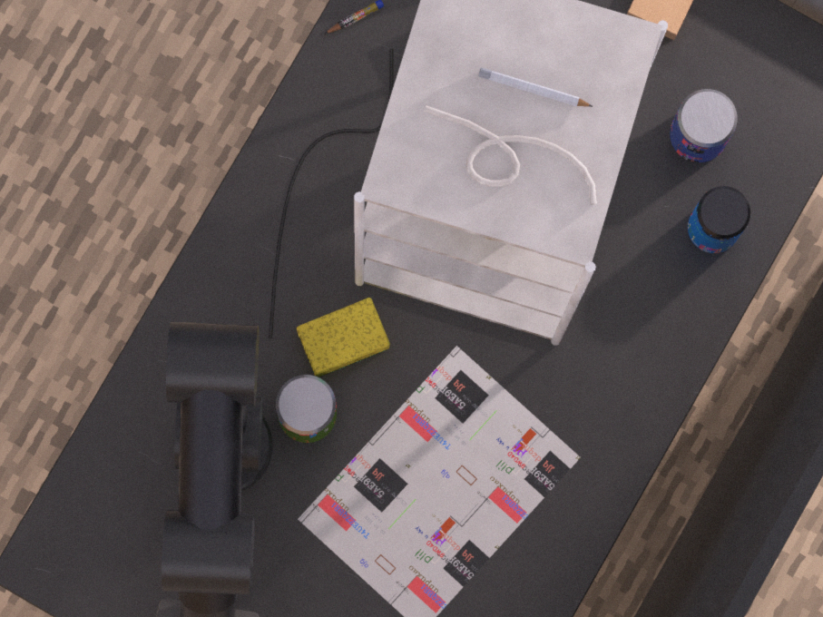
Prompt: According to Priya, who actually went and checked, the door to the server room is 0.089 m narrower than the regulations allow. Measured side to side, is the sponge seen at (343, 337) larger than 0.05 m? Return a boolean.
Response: True

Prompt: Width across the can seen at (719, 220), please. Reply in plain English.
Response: I'd estimate 0.06 m.

